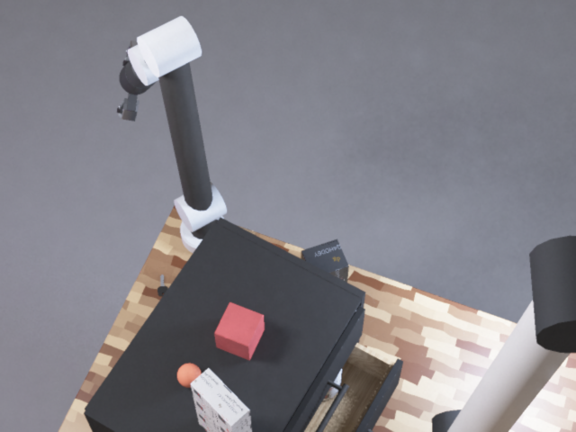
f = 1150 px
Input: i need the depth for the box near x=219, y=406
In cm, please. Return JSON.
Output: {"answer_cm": 166}
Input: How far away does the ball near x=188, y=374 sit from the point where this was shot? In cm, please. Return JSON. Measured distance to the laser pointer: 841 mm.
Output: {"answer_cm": 184}
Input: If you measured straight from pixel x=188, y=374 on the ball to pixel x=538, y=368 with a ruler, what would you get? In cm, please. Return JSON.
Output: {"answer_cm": 59}
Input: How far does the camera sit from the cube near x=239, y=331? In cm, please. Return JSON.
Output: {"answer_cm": 185}
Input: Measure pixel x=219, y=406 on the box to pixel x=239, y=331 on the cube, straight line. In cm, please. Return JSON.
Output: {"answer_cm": 21}
